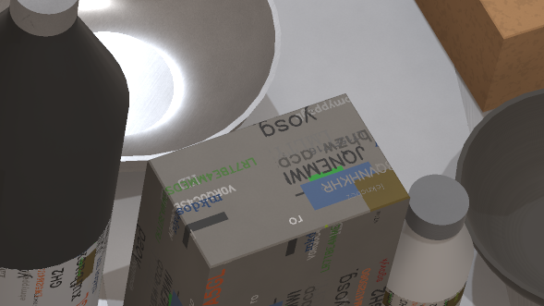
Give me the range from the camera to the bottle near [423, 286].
Close to 6 ft.
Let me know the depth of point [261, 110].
About 6.5 ft from the camera.
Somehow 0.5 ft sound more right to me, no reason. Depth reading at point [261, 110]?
6.5 ft or so.
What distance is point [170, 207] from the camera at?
It's about 5.7 ft away.
